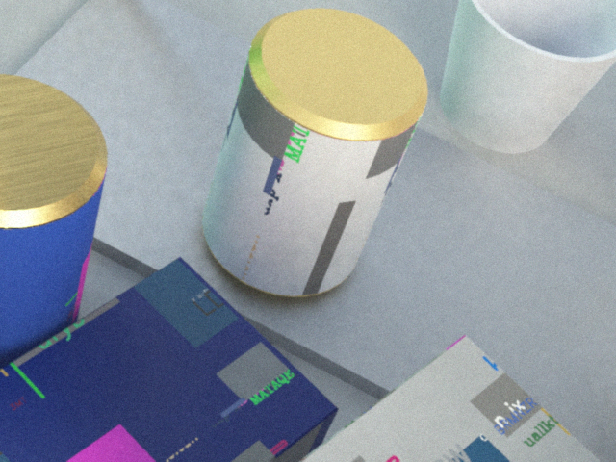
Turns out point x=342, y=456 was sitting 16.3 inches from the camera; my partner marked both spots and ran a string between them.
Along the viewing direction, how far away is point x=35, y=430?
In camera coordinates, point x=35, y=430 has a depth of 21.6 inches.
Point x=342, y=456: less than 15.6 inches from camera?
Nope
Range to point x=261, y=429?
Seen from the camera, point x=261, y=429 lies at a depth of 22.7 inches.
